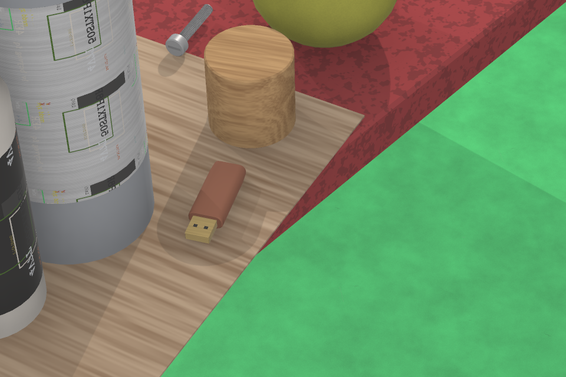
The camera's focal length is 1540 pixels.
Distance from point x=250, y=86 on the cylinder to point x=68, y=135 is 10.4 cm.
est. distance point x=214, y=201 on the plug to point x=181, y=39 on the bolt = 11.2 cm.
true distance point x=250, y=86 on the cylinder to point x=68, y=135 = 10.4 cm.
